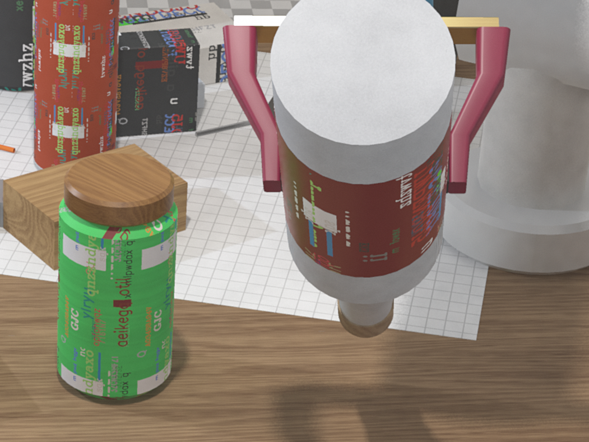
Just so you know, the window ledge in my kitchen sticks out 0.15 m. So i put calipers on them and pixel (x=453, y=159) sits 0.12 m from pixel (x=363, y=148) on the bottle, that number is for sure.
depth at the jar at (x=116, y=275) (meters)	0.9
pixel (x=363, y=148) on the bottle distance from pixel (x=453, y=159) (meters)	0.12
